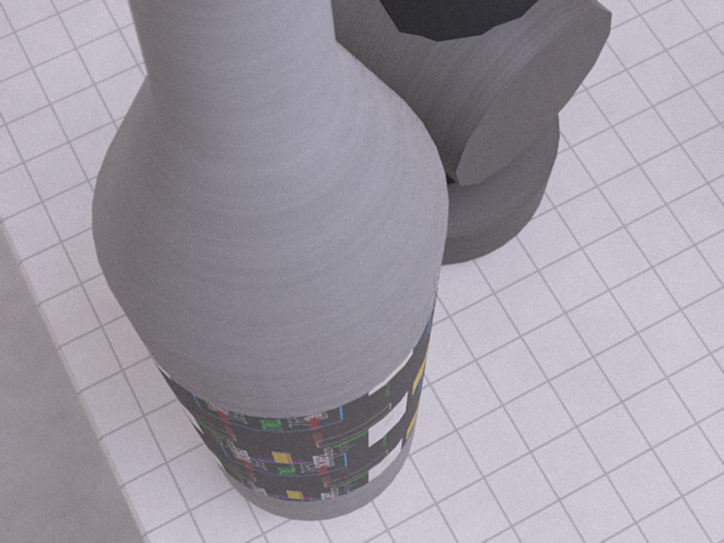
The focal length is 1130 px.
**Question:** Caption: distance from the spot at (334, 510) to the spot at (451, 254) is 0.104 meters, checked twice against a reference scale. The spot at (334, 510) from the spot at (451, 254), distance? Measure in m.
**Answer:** 0.104 meters.

